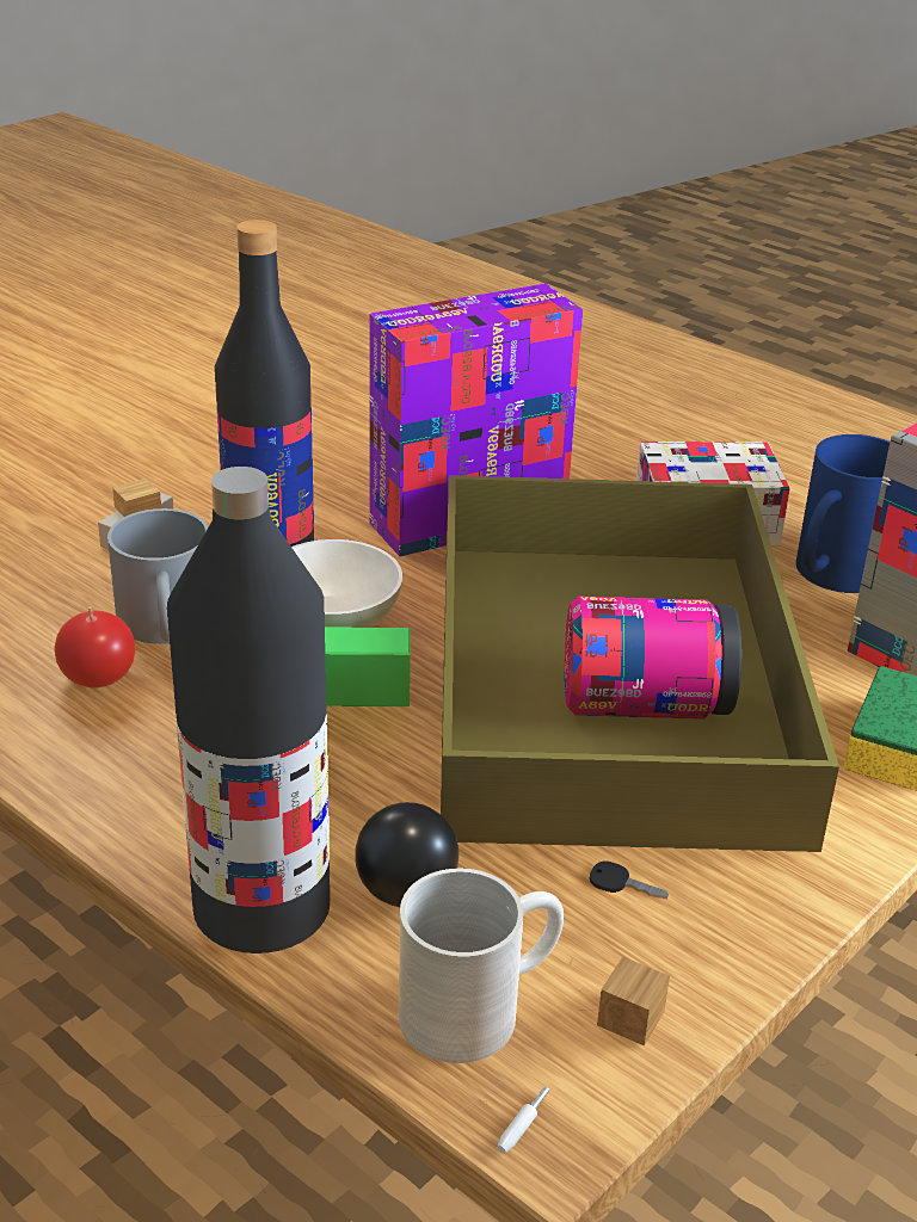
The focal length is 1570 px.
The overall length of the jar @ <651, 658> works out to 12.8 centimetres.
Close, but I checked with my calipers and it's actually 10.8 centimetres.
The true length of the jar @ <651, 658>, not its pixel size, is 10.8 centimetres.
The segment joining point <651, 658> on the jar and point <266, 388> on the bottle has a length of 31 centimetres.
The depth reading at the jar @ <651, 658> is 95.4 centimetres.
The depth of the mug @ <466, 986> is 73.9 centimetres.
